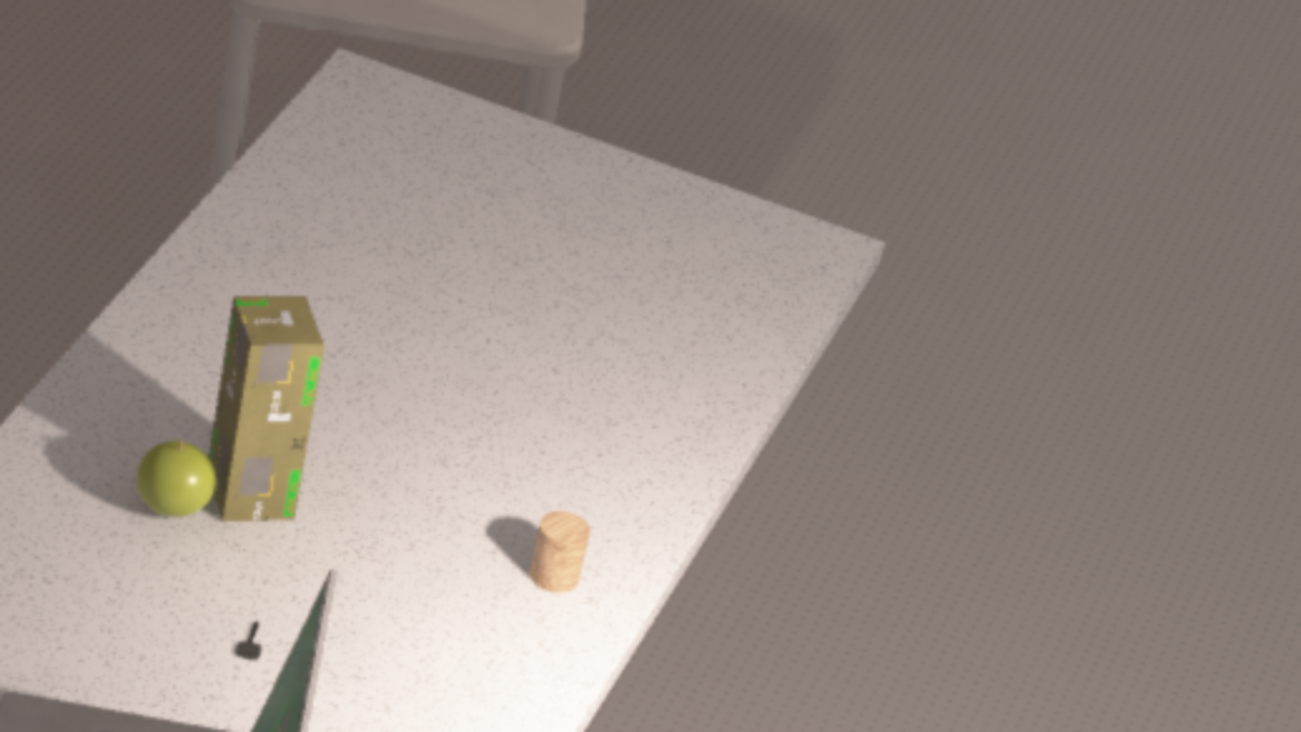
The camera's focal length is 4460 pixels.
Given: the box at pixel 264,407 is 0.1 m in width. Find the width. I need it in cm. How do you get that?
Physical size ~ 10.0 cm (your figure)
Answer: 10.0 cm
